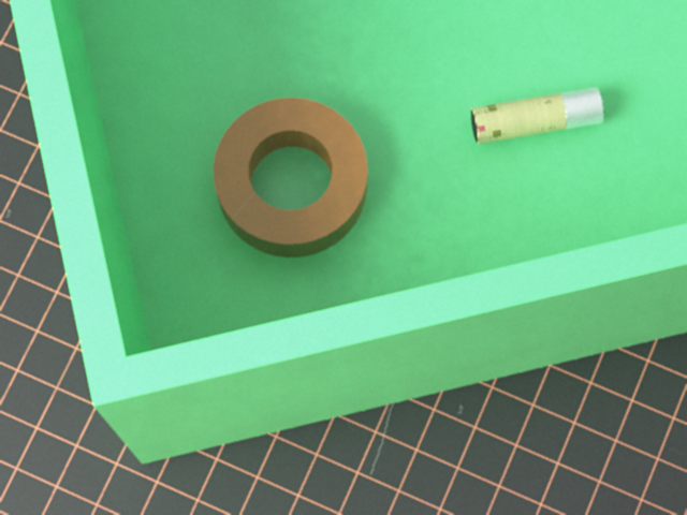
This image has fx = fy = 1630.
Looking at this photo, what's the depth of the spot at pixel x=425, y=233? Roughly 24.9 inches
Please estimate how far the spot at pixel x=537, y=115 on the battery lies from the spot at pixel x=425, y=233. Roughly 2.5 inches
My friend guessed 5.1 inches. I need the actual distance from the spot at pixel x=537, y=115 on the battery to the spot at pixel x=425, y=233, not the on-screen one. Roughly 2.5 inches
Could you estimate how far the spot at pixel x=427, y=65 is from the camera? Roughly 25.6 inches
